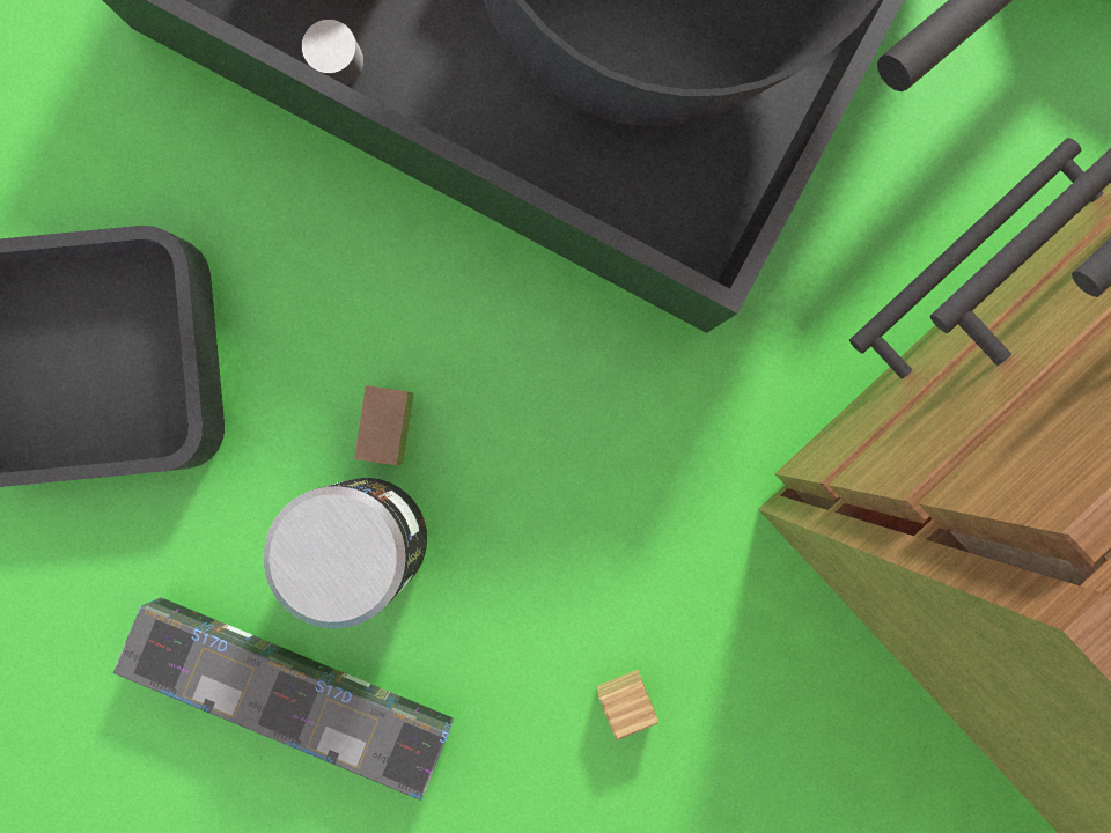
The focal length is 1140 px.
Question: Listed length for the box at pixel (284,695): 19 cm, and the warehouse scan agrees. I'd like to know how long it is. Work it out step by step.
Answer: Actual size ~ 19.0 cm (given)
Answer: 19.0 cm
